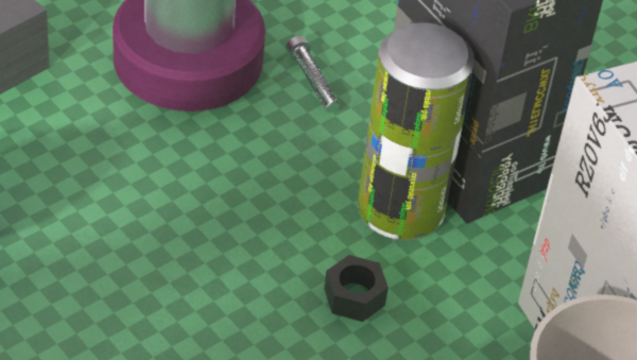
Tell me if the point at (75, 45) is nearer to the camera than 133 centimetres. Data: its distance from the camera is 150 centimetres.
No
